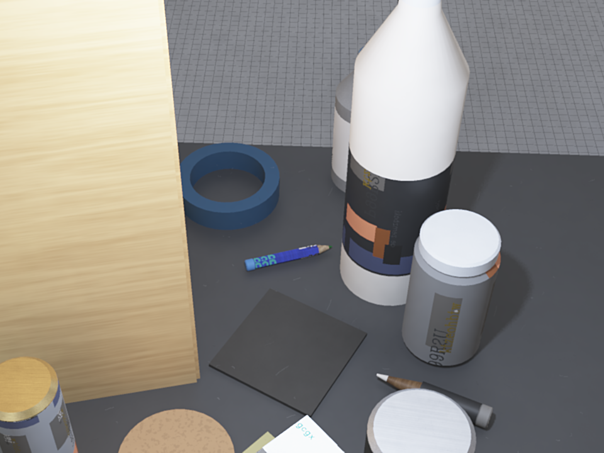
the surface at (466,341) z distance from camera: 789 mm
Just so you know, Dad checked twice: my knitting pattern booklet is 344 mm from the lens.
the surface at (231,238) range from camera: 917 mm
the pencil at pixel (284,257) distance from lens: 889 mm
